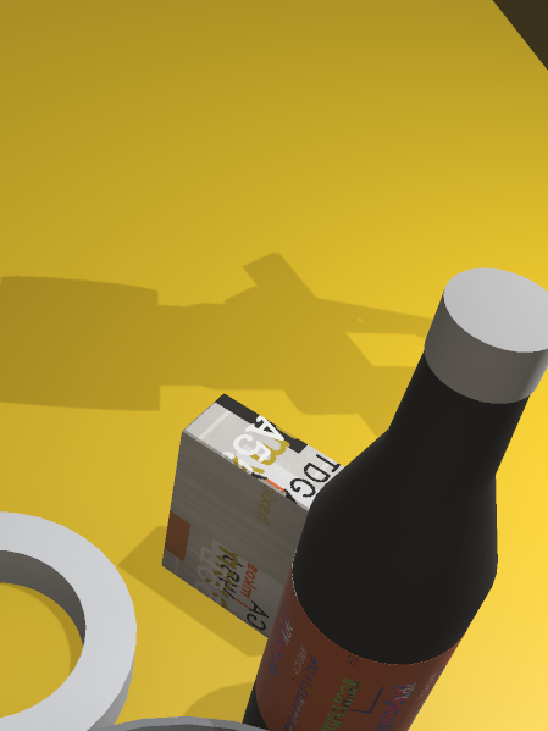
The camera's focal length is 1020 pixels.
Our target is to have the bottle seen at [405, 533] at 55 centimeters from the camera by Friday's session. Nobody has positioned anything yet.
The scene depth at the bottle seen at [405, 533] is 27.5 centimeters.
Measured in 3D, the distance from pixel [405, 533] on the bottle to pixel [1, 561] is 21.1 centimeters.
